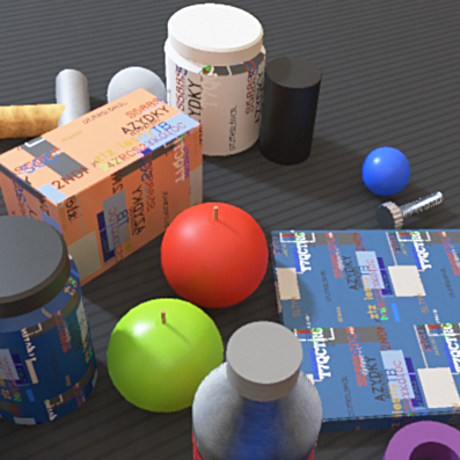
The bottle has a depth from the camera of 266 millimetres.
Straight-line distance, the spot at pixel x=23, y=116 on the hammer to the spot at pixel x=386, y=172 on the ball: 295 millimetres.
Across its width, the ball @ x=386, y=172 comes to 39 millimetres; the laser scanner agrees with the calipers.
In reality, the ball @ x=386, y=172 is 39 millimetres wide.
